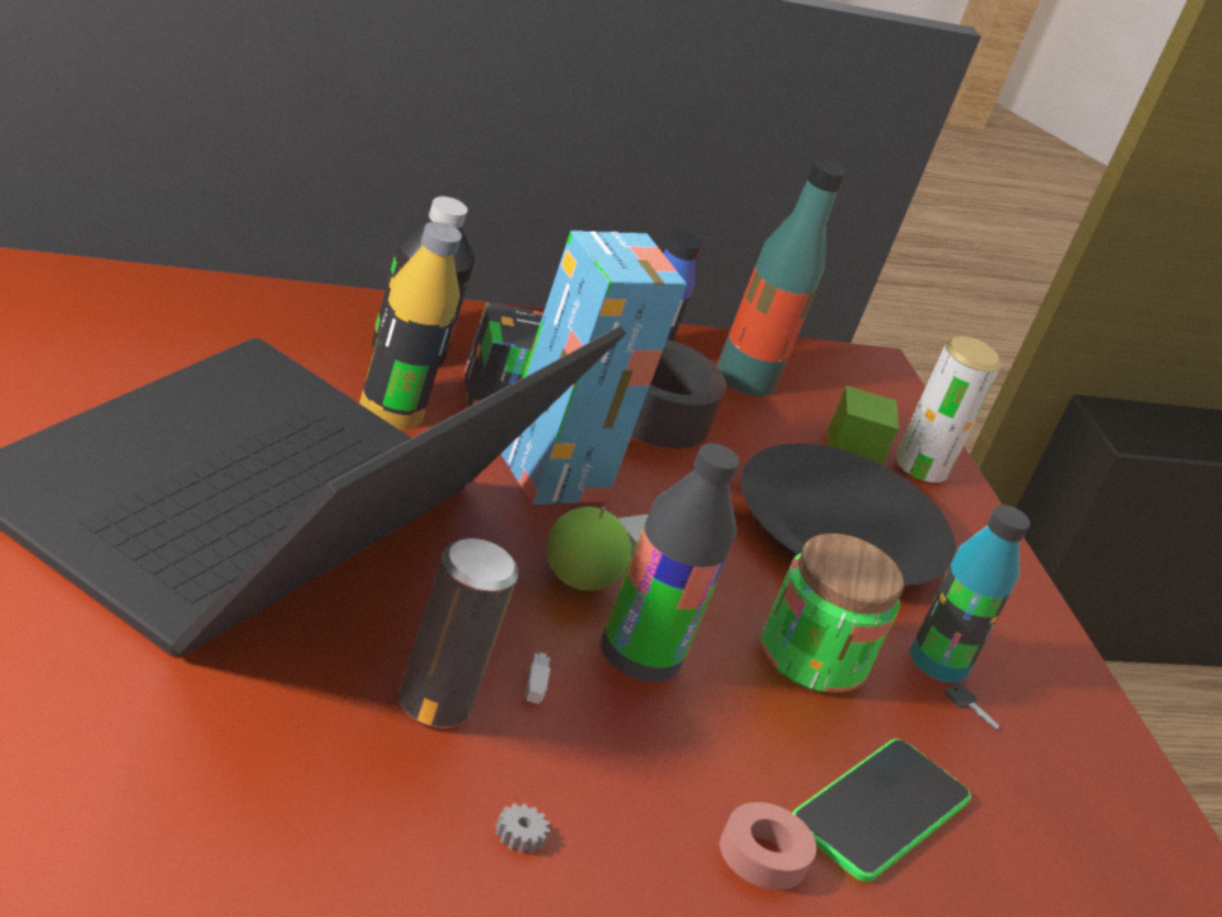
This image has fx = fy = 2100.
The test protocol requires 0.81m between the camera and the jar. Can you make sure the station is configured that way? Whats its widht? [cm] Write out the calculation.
Depth ~ 161.1 cm
Opposite edges: (781, 589), (884, 637)
Span in the image = sqrt((884 - 781)**2 + (637 - 589)**2) = 114 px
Physical span = depth * span in the image / focal length = 161.1 * 114 / 2100 = 8.7 cm
